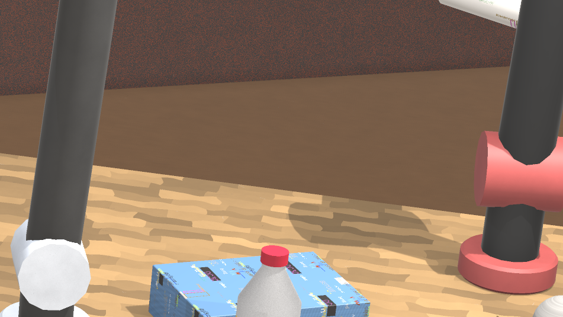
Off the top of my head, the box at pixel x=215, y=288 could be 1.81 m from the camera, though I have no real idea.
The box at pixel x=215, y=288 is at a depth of 2.96 m.
